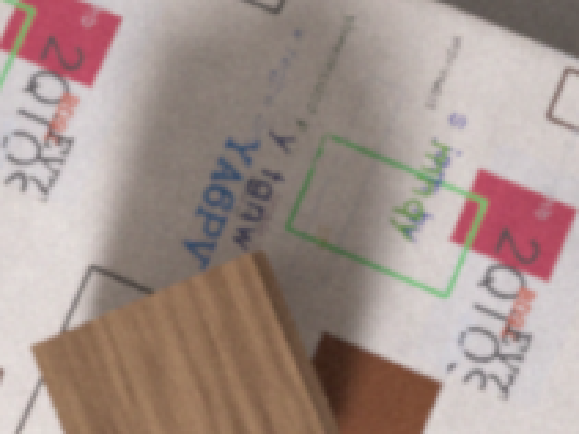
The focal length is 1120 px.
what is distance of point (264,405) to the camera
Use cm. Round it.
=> That's 18cm.
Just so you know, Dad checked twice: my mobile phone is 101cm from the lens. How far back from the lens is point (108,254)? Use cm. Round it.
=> Maybe 22cm.
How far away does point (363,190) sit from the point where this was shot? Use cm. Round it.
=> The depth is 22cm.
